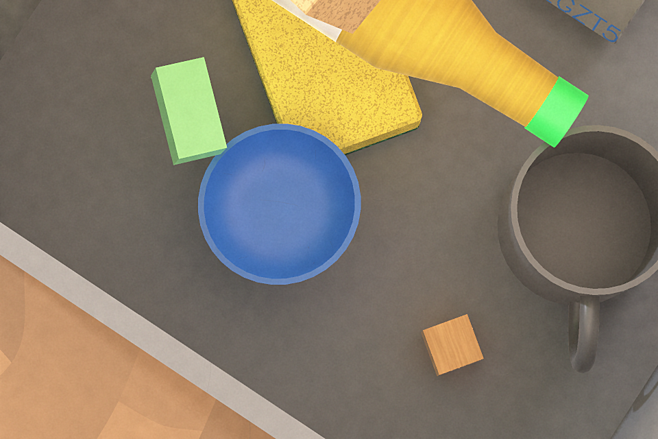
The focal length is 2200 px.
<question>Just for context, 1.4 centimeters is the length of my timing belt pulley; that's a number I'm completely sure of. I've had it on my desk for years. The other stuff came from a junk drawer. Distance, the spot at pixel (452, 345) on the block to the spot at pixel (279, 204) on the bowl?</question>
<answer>11.4 centimeters</answer>
